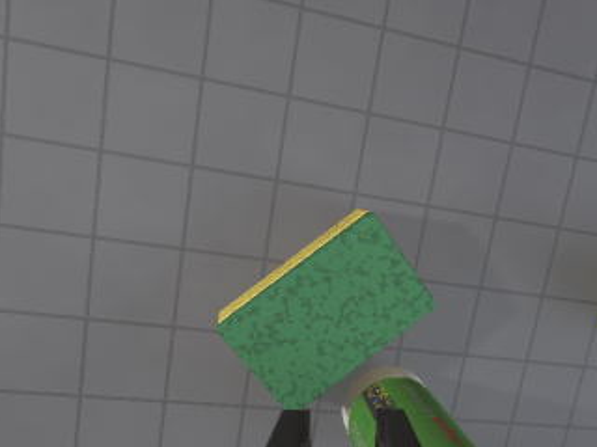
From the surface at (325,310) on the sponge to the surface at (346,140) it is 8.7 centimeters.
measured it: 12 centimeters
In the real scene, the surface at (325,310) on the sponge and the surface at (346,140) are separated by 12 centimeters, point to point.
